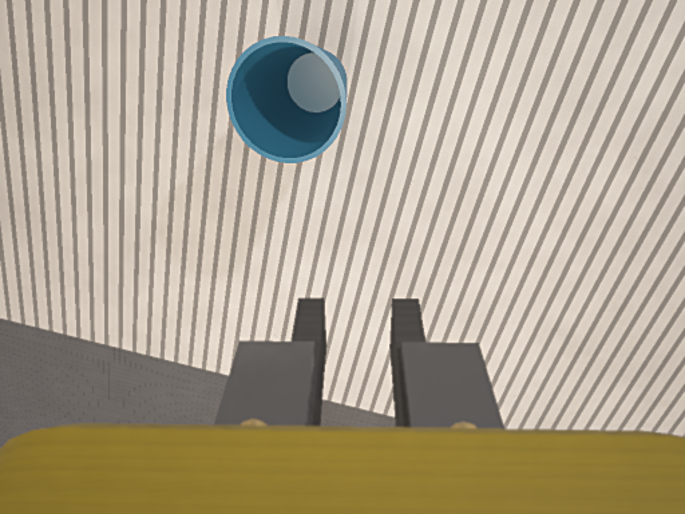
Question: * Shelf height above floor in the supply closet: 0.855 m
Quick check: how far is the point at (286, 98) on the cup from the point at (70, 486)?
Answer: about 0.325 m

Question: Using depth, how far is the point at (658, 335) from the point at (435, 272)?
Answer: about 0.202 m

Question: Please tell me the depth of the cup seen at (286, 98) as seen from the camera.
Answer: about 0.354 m

